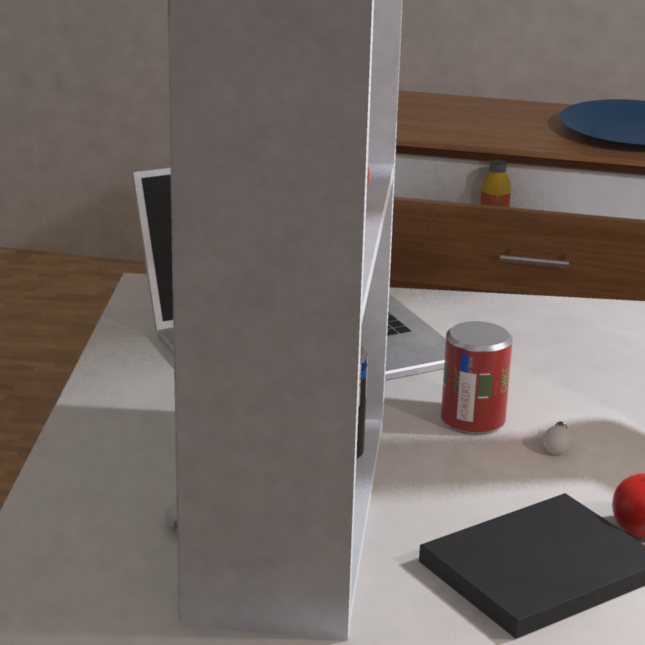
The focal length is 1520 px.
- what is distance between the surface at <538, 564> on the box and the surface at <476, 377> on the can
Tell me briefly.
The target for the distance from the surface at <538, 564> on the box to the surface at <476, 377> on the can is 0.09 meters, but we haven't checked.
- Just about 0.29 meters.
